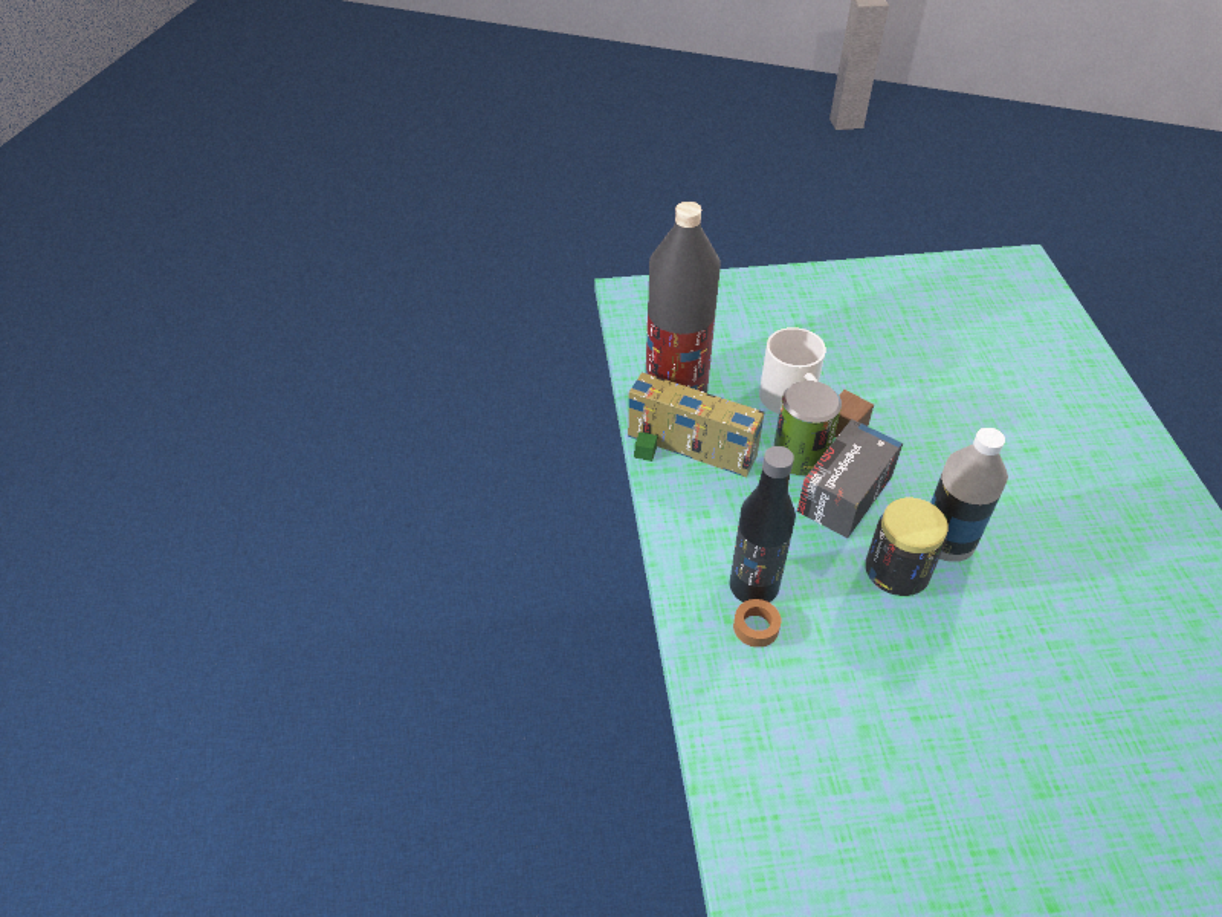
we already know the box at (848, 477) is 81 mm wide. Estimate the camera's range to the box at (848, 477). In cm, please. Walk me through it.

Physical span = 8.1 cm (from the question)
Opposite edges: (821, 457), (876, 496)
Span in pixels = √((876 - 821)² + (496 - 457)²) = 67 px
Focal length ≈ 990 px
Depth = focal length × physical span / span in pixels = 990 × 8.1 / 67 = 119.7 cm
